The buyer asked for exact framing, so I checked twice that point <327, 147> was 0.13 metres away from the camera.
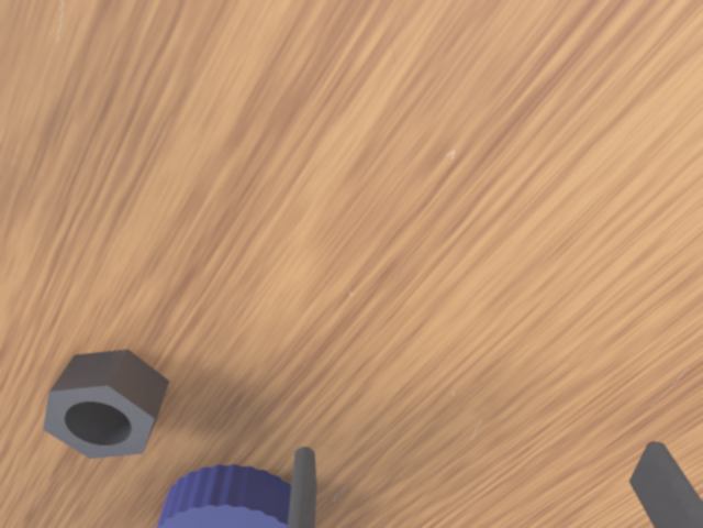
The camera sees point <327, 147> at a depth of 0.13 metres.
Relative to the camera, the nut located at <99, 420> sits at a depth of 0.17 metres.
